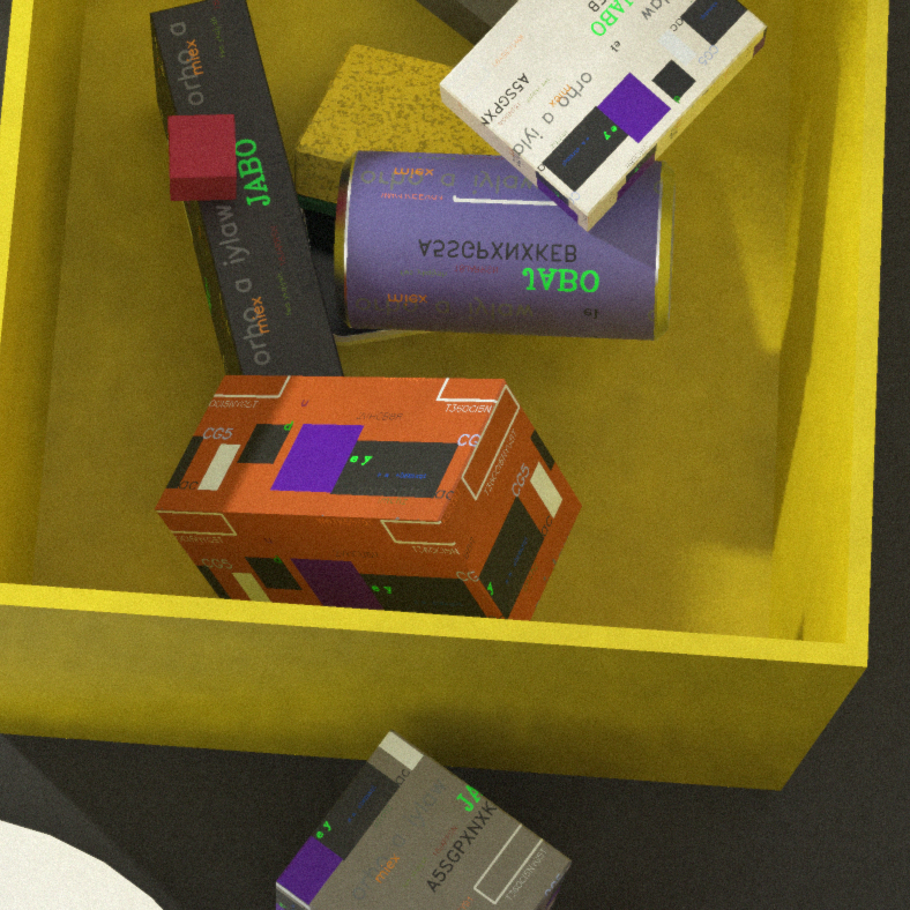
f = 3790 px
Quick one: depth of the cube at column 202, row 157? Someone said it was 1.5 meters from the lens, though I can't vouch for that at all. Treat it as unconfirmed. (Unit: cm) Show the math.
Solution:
Actual size ≈ 2.4 cm
Edge pixels: (168, 158), (234, 156)
Size in pixels = √((234 − 168)² + (158 − 156)²) = 66 px
Distance from the camera = focal length × actual size / size in pixels = 3790 × 2.4 / 66 = 137.8 cm
